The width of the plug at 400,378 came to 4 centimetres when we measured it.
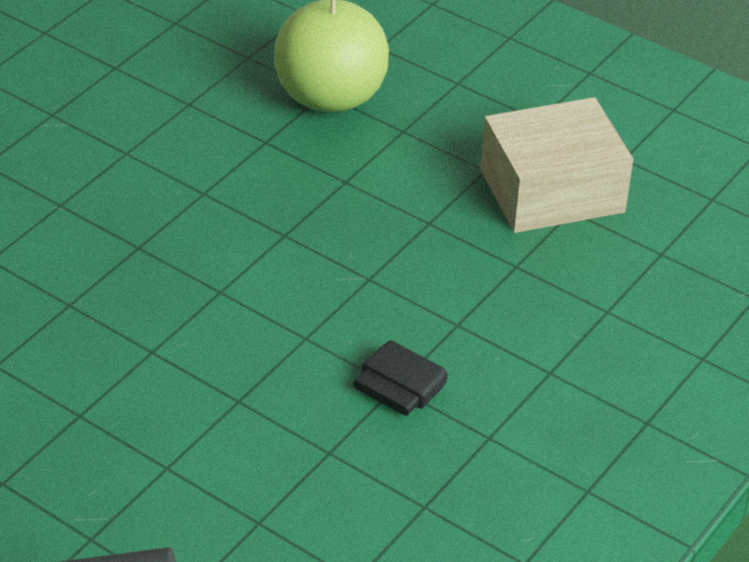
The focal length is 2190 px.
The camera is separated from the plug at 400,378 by 110.7 centimetres.
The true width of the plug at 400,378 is 4 centimetres.
